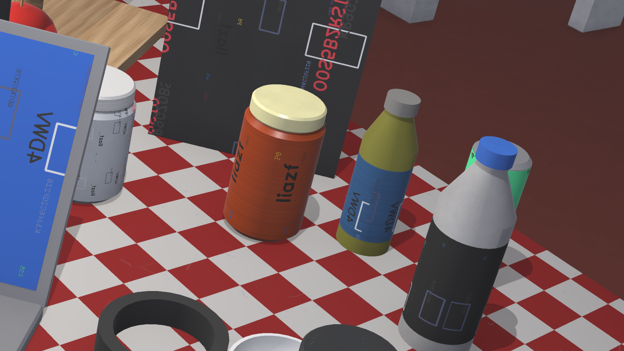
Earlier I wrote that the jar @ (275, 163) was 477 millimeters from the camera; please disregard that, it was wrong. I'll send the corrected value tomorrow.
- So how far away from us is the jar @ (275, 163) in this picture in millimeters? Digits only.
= 994
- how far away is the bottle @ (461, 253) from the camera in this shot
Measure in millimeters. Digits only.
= 895
